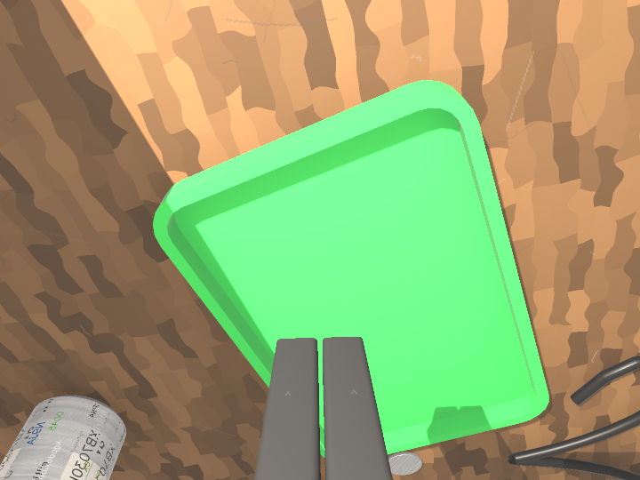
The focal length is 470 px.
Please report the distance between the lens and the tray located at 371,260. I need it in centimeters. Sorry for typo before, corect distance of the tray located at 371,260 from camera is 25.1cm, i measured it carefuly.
25.1cm
